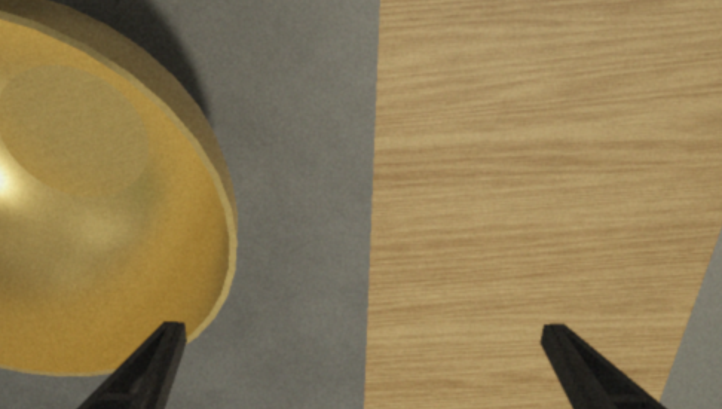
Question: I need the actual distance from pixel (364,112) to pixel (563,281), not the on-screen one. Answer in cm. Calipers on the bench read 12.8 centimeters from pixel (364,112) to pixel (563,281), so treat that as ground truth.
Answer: 12.8 centimeters.

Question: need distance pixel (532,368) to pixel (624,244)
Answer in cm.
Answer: ~8.6 centimeters.

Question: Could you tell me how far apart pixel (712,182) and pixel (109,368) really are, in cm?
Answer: ~24.9 centimeters.

